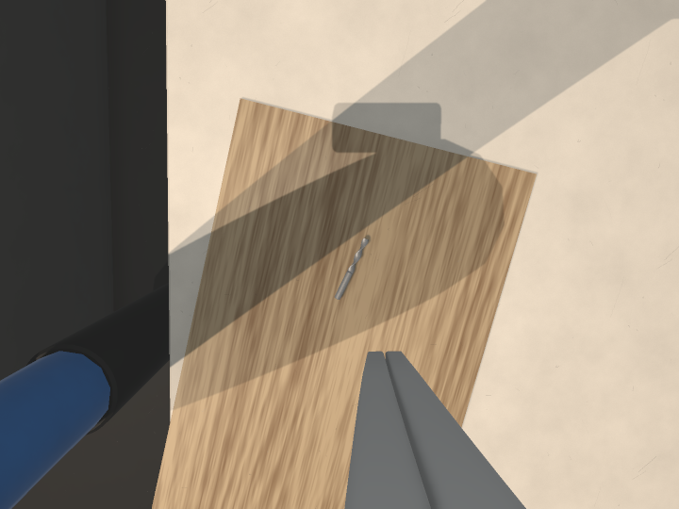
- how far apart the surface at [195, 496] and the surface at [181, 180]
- 12.2 inches
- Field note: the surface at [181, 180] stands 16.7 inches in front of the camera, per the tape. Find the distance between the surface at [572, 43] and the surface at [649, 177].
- 5.3 inches
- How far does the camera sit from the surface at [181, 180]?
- 16.7 inches
